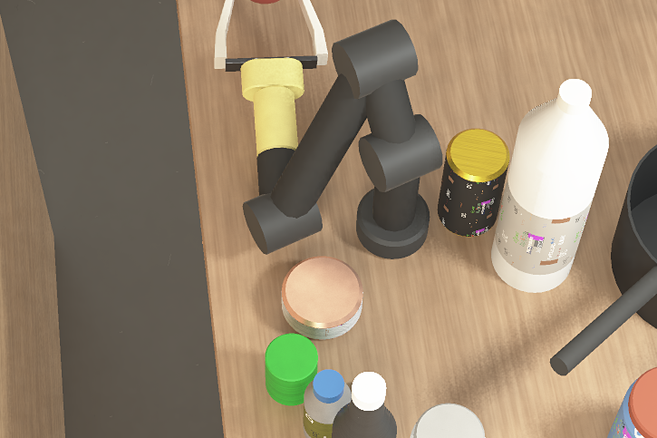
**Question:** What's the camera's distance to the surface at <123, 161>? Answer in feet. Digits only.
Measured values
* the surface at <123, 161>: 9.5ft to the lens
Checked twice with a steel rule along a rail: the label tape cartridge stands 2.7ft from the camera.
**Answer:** 9.5

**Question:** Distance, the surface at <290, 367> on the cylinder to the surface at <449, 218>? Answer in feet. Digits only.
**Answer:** 0.8

